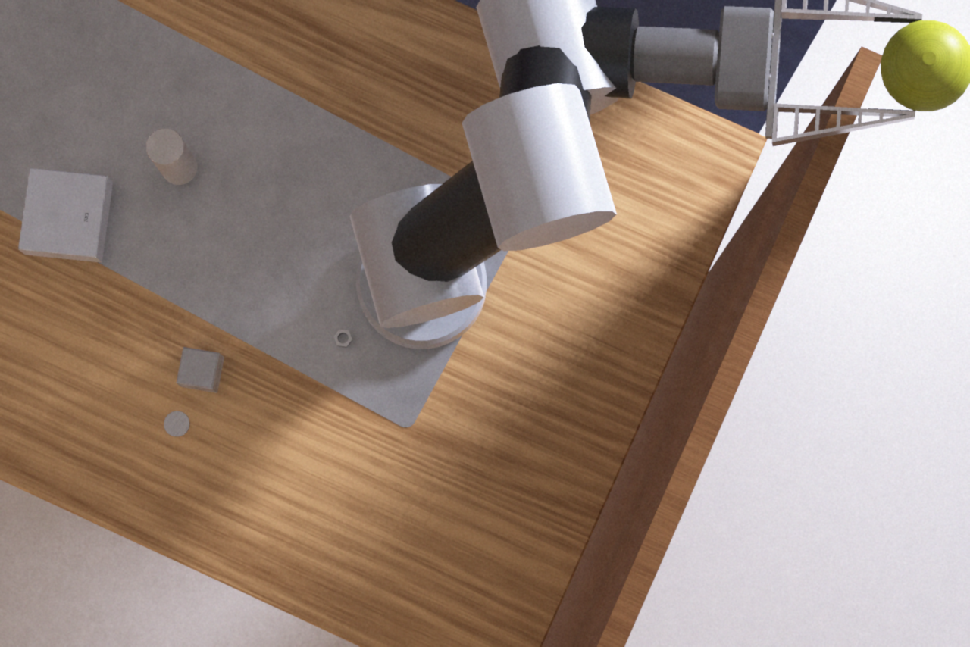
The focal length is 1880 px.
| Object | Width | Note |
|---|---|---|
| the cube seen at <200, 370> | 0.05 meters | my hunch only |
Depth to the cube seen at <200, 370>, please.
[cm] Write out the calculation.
Physical size ≈ 4.0 cm
Edge pixels: (180, 366), (221, 373)
Size in pixels = √((221 - 180)² + (373 - 366)²) = 42 px
Depth = focal length · physical size / size in pixels = 1880 · 4.0 / 42 = 179.0 cm
